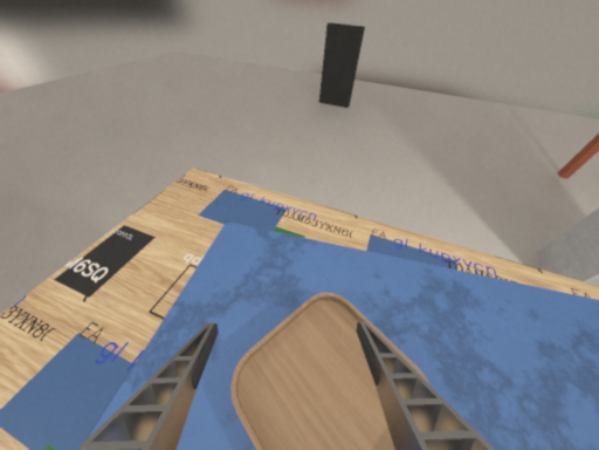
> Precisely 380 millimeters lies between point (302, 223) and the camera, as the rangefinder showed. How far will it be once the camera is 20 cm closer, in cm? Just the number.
18
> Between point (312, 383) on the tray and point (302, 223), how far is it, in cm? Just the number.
22.4
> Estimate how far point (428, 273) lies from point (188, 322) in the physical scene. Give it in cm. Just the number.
32.4
